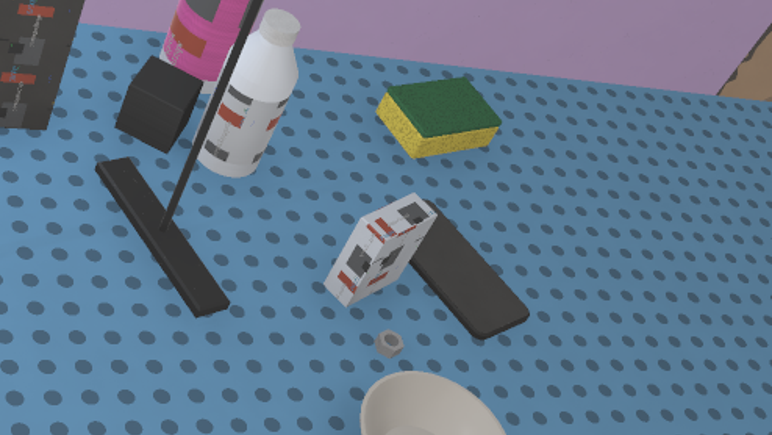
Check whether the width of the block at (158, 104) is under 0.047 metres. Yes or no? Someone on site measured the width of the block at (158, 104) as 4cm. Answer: yes
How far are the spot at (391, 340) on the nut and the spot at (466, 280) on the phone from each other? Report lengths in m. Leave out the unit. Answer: 0.082
